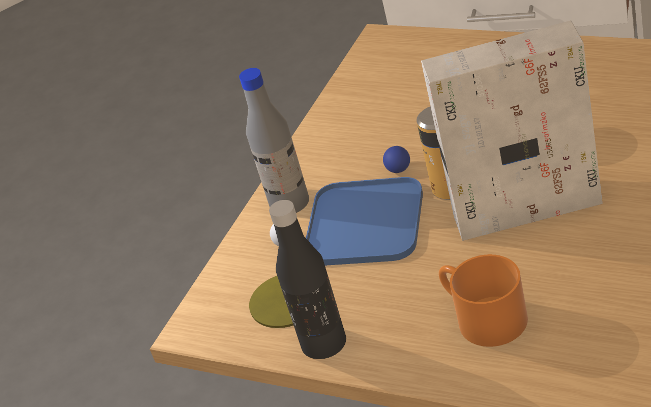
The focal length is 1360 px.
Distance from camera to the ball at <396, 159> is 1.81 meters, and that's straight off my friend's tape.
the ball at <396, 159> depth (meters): 1.81
